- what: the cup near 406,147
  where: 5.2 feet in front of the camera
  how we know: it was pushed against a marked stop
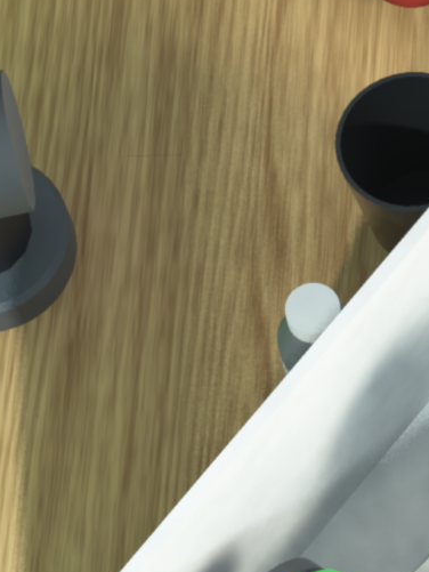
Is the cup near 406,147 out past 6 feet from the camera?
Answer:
No
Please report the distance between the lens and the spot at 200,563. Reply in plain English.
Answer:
The camera is 4.5 feet from the spot at 200,563.
